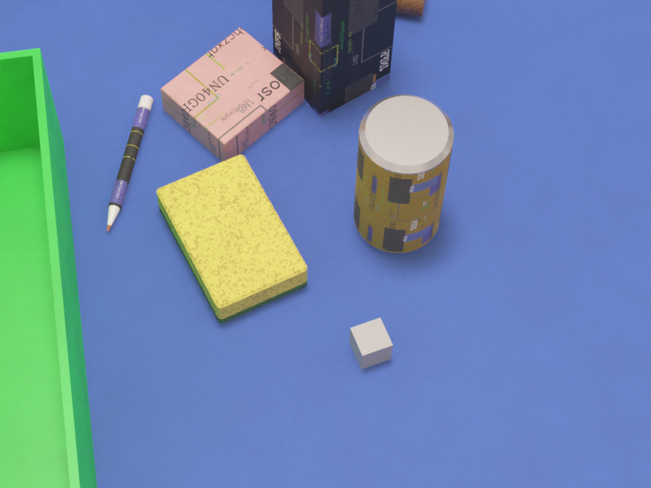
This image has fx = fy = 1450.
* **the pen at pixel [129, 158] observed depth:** 112 cm
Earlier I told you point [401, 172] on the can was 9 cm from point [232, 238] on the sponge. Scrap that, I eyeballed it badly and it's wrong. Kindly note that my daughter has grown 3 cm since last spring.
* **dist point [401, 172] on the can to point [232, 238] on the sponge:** 15 cm
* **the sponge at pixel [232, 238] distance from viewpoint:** 107 cm
